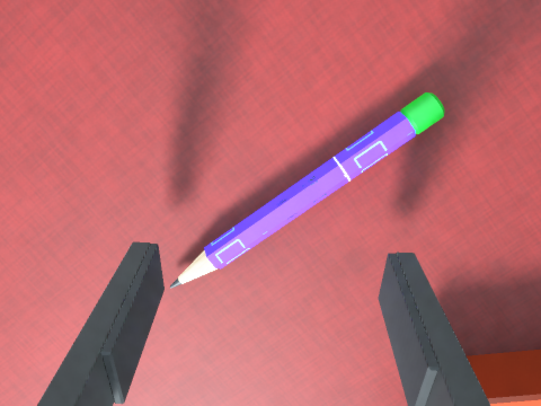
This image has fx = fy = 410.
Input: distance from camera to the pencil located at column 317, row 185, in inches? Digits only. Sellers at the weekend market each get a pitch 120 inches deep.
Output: 4.9
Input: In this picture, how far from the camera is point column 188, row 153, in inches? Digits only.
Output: 5.2
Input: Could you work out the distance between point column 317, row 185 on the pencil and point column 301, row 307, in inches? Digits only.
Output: 1.8
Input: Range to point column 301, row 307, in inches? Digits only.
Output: 5.6
